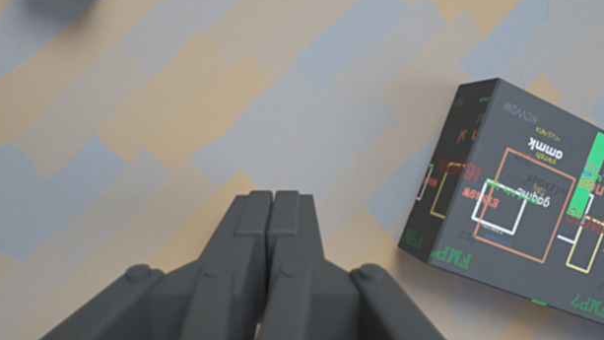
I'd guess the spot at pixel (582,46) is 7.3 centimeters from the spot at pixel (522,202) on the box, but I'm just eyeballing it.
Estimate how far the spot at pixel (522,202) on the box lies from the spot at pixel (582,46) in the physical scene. 7.9 centimeters
